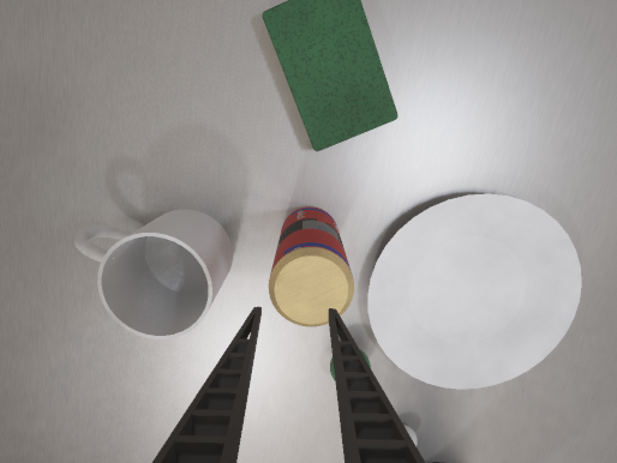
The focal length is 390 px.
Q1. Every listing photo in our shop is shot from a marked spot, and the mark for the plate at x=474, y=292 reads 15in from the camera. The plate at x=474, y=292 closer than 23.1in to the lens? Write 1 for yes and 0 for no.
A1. 1

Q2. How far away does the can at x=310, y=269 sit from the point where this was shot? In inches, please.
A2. The depth is 9.2in.

